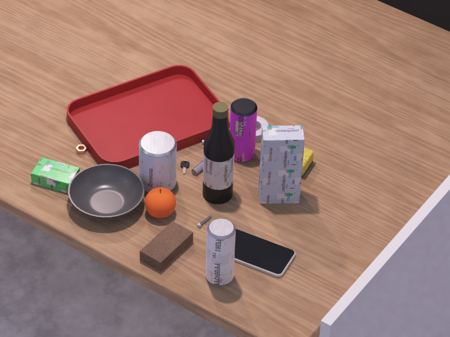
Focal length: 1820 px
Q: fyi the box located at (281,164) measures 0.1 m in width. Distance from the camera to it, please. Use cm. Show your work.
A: True size = 10.0 cm (your figure)
Edges: (260, 163), (302, 165)
Size in pixels = √((302 - 260)² + (165 - 163)²) = 42 px
Depth = focal length × true size / size in pixels = 1820 × 10.0 / 42 = 433.3 cm
